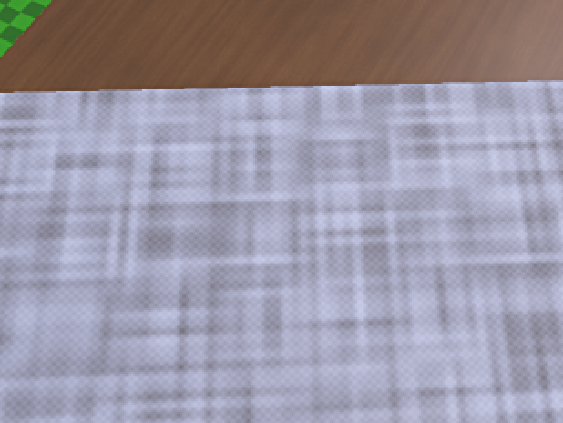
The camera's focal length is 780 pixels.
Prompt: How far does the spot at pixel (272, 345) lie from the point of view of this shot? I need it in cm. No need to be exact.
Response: 24 centimetres, roughly.

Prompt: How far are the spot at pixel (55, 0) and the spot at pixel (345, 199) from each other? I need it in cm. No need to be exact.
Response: 14 centimetres

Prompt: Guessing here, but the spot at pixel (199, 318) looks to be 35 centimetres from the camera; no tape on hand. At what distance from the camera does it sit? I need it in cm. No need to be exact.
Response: 24 centimetres from the camera.

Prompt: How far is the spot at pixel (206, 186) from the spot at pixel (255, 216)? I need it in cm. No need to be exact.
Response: I'd say 2 centimetres.

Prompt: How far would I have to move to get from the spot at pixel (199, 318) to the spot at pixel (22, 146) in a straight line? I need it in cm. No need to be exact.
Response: Looks like 9 centimetres.

